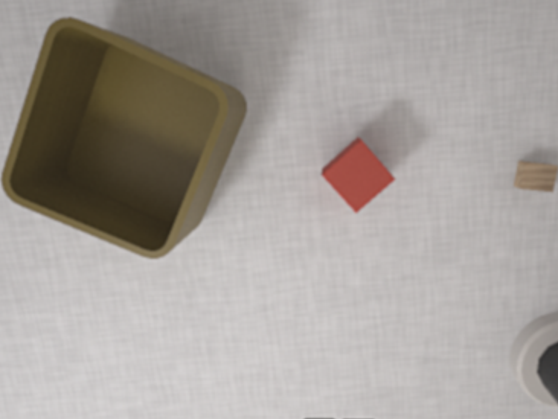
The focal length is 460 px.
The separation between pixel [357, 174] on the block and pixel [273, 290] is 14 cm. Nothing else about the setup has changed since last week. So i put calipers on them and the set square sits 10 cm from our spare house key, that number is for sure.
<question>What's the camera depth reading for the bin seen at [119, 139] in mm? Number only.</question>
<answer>403</answer>
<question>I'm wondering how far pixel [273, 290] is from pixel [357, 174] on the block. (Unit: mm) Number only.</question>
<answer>140</answer>
